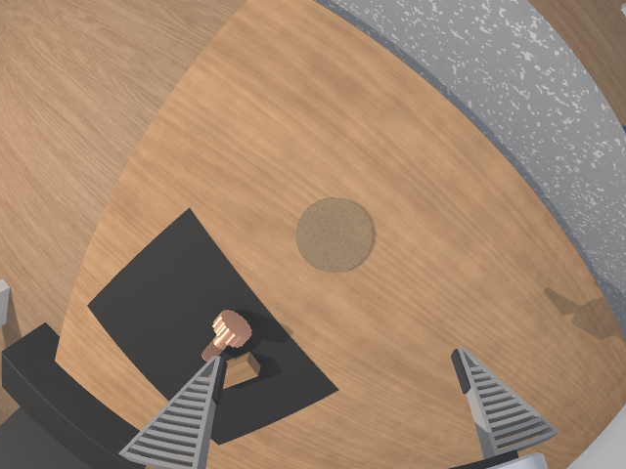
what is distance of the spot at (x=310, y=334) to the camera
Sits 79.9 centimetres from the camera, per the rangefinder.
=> 79.9 centimetres
